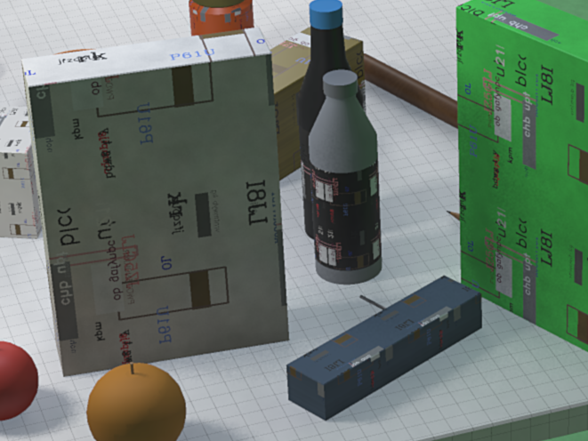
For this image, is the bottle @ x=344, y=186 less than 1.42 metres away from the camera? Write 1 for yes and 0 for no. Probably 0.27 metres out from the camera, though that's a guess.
0
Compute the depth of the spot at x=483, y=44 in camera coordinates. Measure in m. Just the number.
1.99
